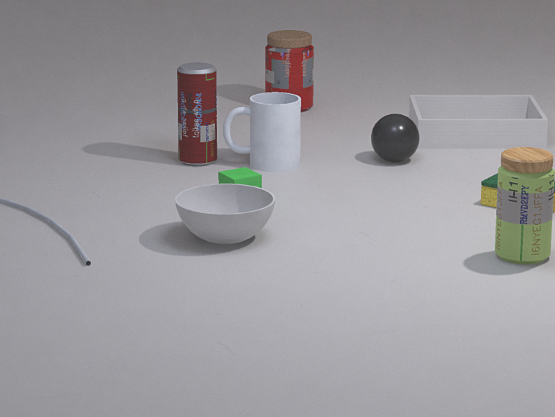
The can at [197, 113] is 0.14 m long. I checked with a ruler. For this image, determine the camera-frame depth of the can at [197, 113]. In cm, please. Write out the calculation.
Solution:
True span = 14.0 cm, as given
Edges: (197, 62), (197, 166)
Span in the image = 166 - 62 = 104 px
Focal length ≈ 1670 px
Distance = focal length × true span / span in the image = 1670 × 14.0 / 104 = 224.8 cm
